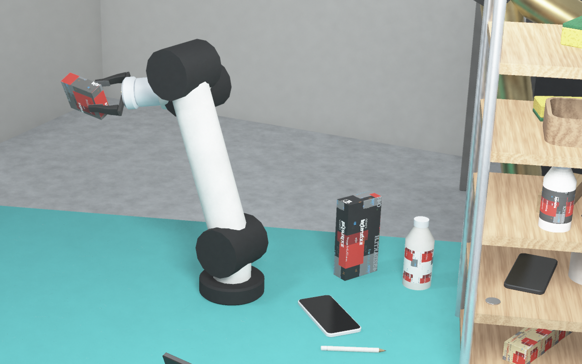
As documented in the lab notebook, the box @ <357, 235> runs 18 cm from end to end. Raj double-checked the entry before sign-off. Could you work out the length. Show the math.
Physical size ~ 18.0 cm, as given
So the length is 18.0 cm.
